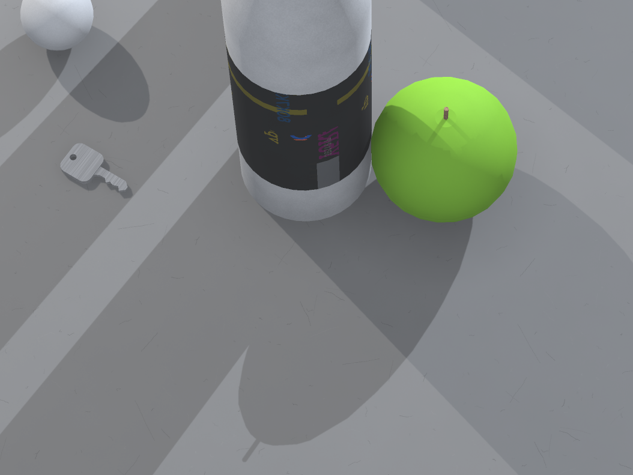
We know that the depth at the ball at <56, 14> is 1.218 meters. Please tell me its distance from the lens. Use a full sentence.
Measured from the camera, the ball at <56, 14> is 1.218 meters away.
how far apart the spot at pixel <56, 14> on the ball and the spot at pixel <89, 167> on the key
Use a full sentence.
Taking depth into account, the spot at pixel <56, 14> on the ball and the spot at pixel <89, 167> on the key are 0.086 meters apart.
